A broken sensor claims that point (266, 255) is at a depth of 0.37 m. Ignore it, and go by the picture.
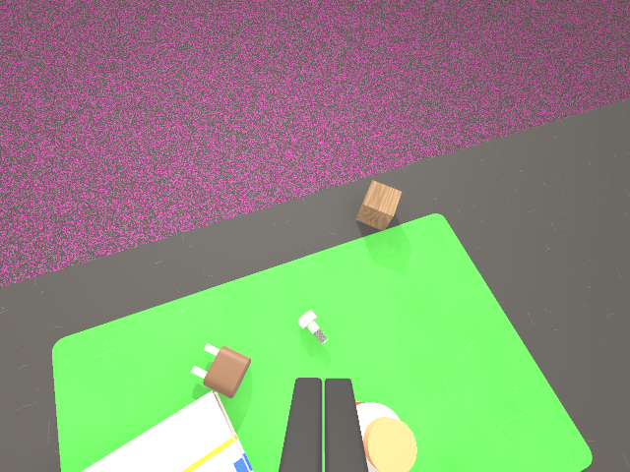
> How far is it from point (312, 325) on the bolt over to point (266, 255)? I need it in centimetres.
9.9 centimeters
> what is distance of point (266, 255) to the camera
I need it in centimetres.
38.2 centimeters
